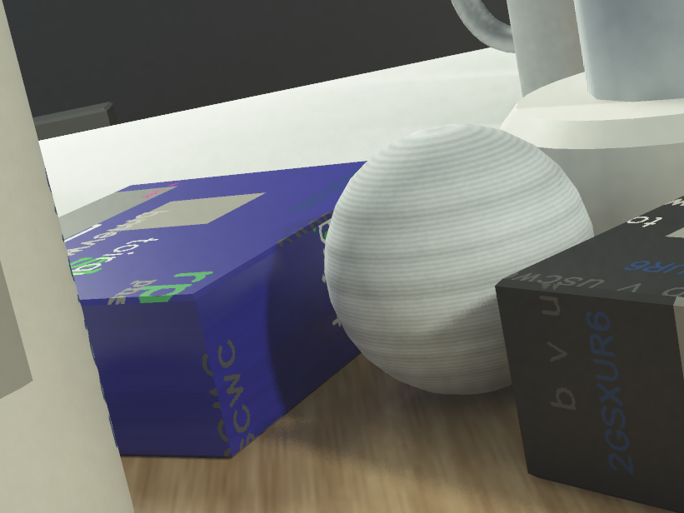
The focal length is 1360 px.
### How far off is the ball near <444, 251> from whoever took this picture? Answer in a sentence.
Measured from the camera, the ball near <444, 251> is 195mm away.

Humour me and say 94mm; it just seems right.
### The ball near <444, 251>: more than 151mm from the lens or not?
yes

